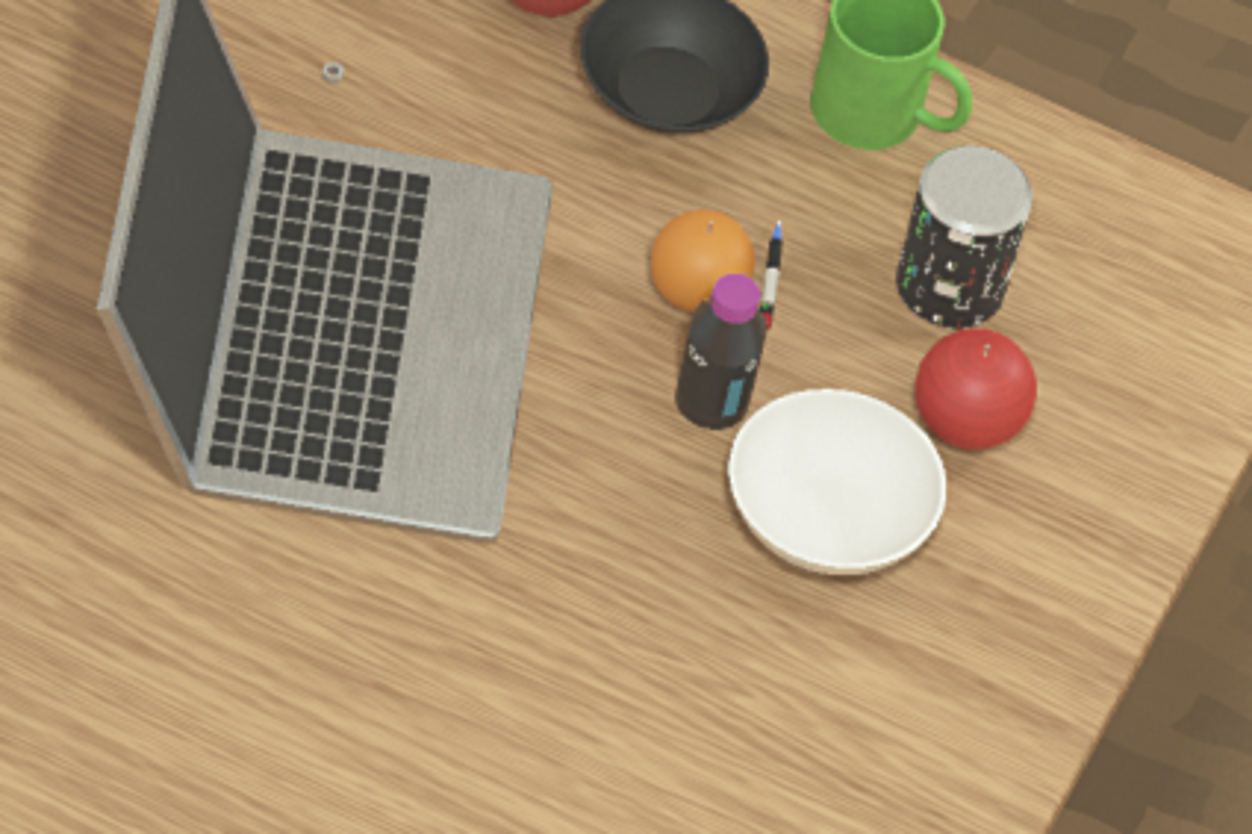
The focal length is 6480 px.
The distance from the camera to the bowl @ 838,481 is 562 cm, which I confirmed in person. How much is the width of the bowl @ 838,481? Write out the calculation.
Distance = 562.0 cm, as given
Edges: (732, 481), (944, 481)
Apparent span = 944 − 732 = 212 px
Real span = distance × apparent span / focal length = 562.0 × 212 / 6480 = 18.4 cm
